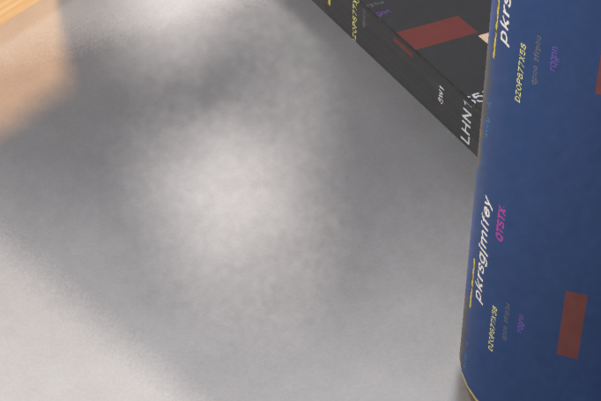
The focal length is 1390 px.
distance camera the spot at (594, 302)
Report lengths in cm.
27.3
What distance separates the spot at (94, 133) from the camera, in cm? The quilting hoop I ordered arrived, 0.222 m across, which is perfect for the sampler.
40.1
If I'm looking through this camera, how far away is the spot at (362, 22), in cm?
43.2
